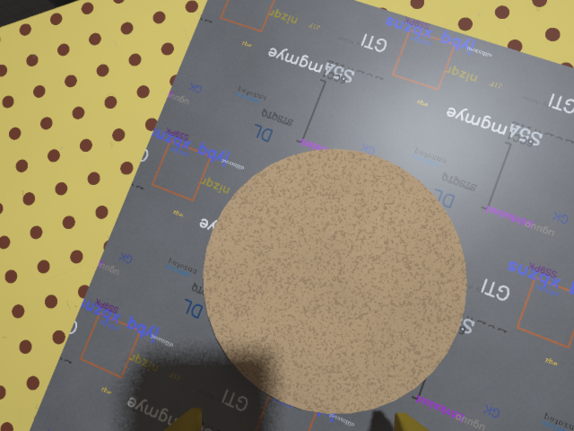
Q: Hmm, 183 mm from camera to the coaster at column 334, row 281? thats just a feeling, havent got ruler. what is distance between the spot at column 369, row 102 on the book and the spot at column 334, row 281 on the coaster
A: 63 mm
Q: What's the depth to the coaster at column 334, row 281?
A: 143 mm
